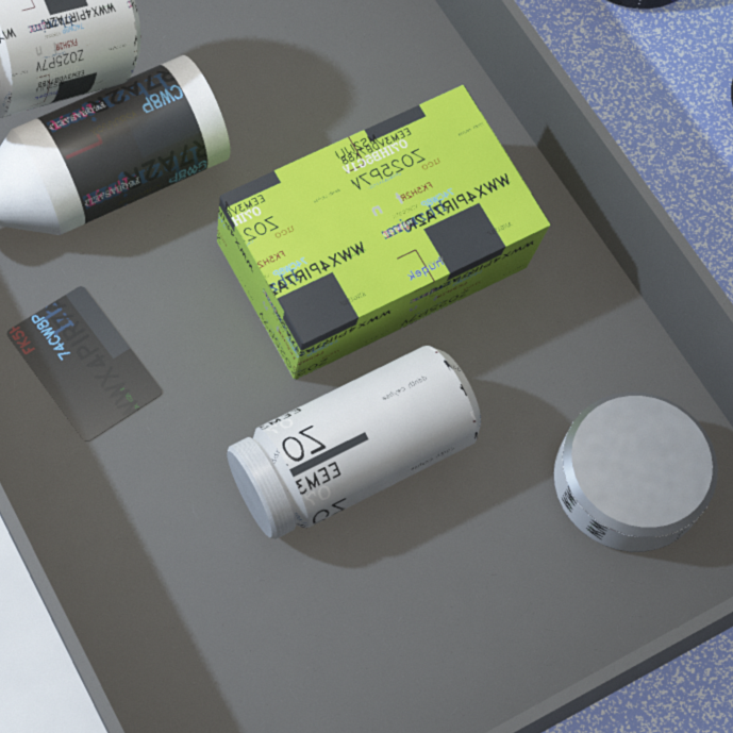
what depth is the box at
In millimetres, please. 874 millimeters
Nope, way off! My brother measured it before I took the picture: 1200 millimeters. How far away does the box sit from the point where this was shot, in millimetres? 1200 millimeters
